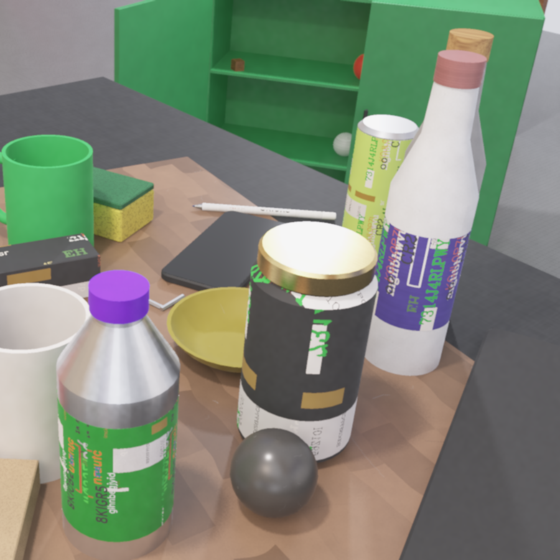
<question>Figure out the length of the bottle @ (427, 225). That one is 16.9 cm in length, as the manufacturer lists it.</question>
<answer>16.9 cm, as you mentioned.</answer>
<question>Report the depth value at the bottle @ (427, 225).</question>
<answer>The camera is 40.6 cm from the bottle @ (427, 225).</answer>
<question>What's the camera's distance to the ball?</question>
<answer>The depth is 33.5 cm.</answer>
